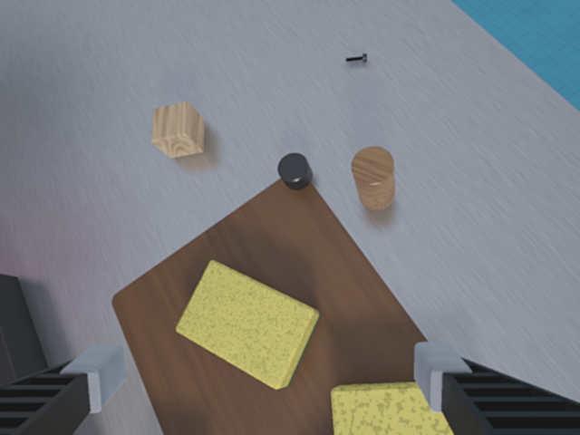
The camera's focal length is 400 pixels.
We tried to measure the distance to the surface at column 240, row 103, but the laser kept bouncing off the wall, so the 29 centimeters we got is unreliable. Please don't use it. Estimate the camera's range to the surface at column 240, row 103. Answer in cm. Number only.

40.2

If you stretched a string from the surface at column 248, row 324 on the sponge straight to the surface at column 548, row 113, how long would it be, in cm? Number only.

28.9

